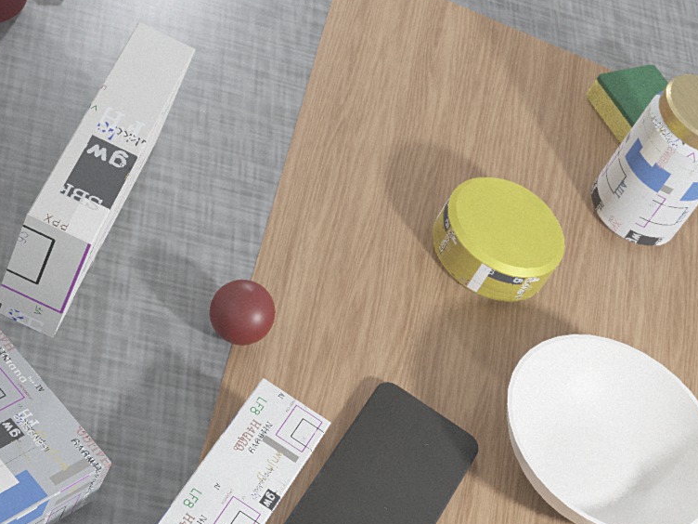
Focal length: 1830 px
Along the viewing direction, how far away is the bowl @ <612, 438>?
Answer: 117 cm
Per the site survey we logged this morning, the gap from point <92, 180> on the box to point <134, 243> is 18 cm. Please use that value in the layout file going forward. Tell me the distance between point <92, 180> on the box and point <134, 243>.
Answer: 18 cm
